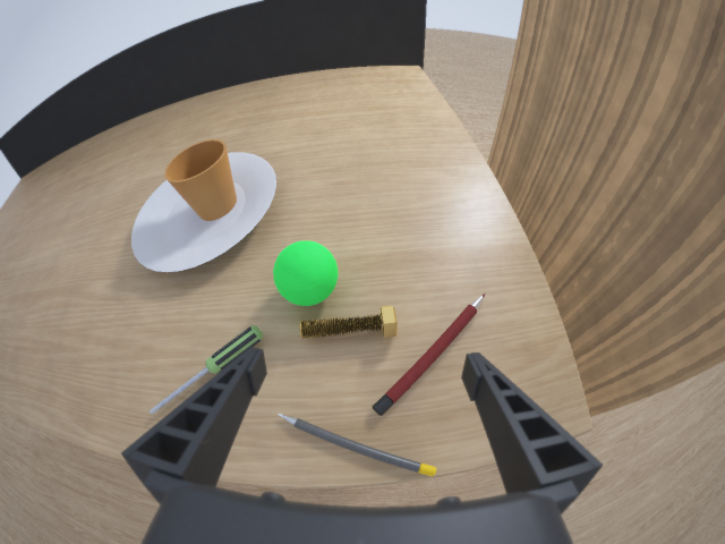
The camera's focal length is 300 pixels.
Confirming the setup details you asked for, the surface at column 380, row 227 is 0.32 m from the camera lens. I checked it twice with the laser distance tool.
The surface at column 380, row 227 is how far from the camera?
0.32 m
